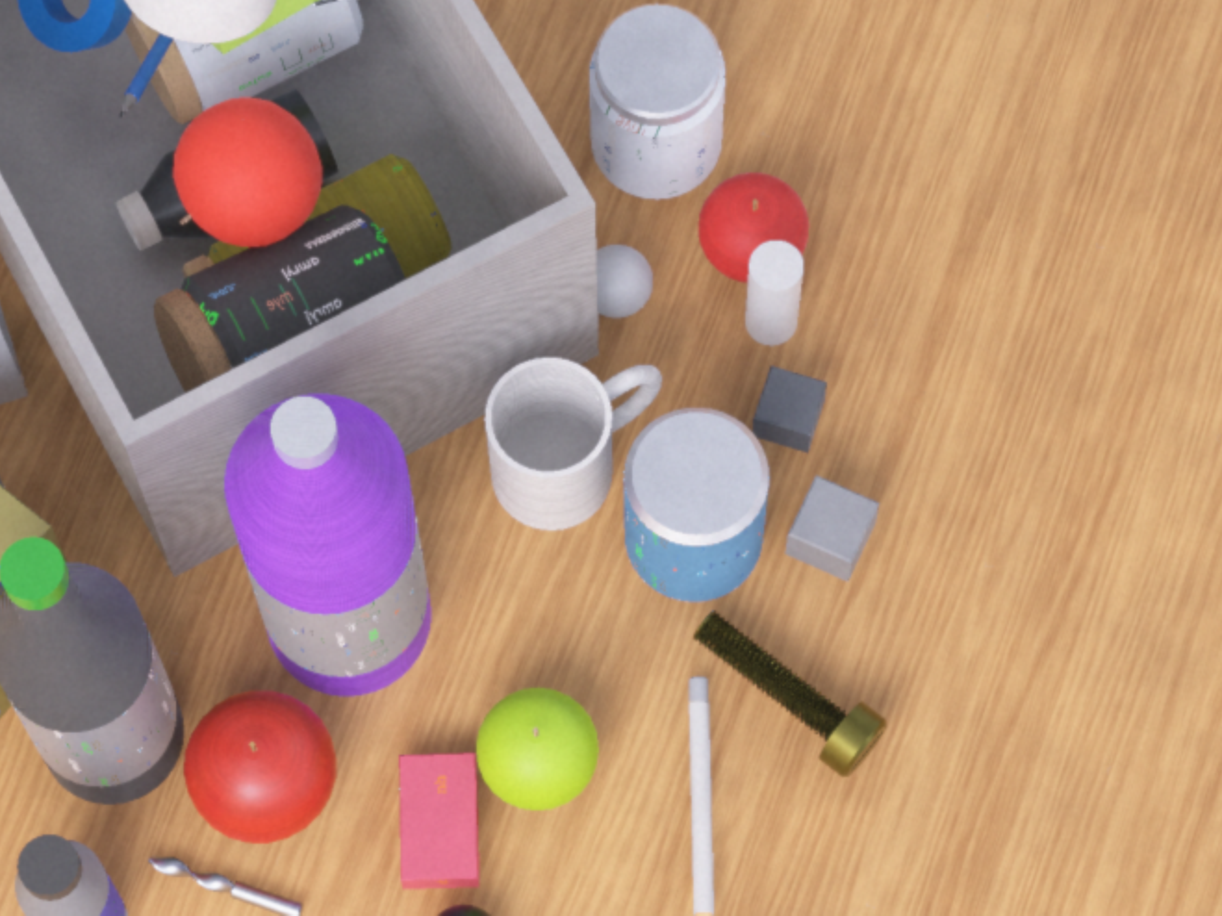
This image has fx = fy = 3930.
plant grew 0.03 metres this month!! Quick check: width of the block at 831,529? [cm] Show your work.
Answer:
Distance from the camera ≈ 207.1 cm
Endpoints: (799, 513), (865, 543)
Apparent size = √((865 - 799)² + (543 - 513)²) = 72 px
Physical size = distance from the camera · apparent size / focal length = 207.1 · 72 / 3930 = 3.8 cm
